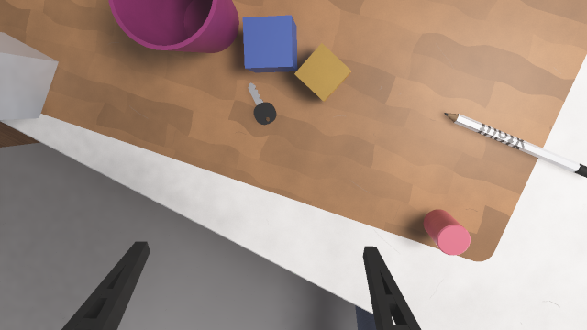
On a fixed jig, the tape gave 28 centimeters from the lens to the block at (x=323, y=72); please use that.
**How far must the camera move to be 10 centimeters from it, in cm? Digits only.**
18

